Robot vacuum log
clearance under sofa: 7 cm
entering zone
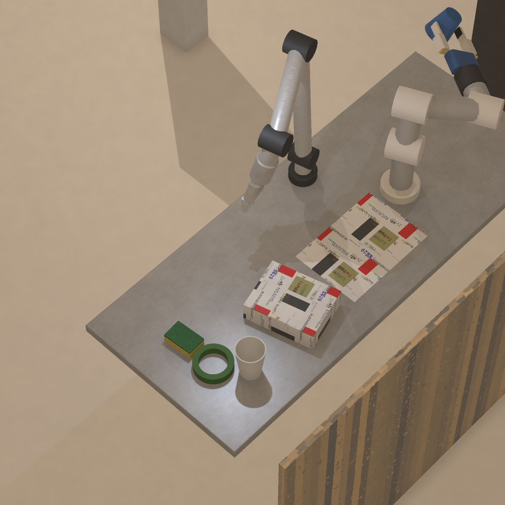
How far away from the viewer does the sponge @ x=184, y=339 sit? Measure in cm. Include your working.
Physical size ≈ 6.2 cm
Opposite edges: (177, 349), (191, 329)
Apparent size = √((191 - 177)² + (349 - 329)²) = 24 px
Focal length ≈ 1640 px
Depth = focal length · physical size / apparent size = 1640 · 6.2 / 24 = 423.7 cm
